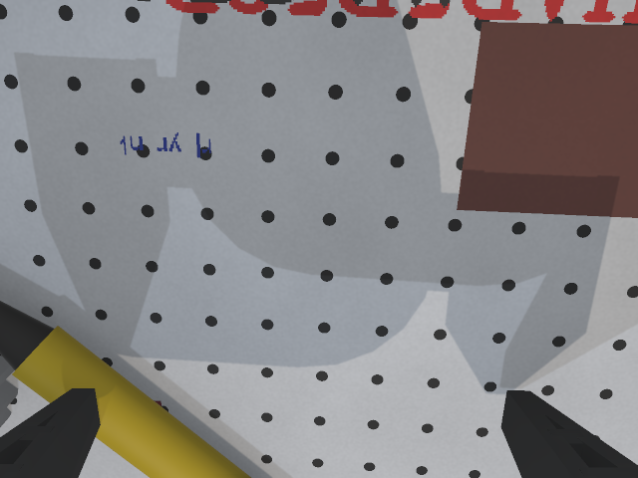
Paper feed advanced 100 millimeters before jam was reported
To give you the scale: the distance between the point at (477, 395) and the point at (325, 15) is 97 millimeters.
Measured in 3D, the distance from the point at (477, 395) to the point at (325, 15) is 97 millimeters.
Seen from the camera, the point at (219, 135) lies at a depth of 116 millimeters.
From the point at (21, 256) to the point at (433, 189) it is 99 millimeters.
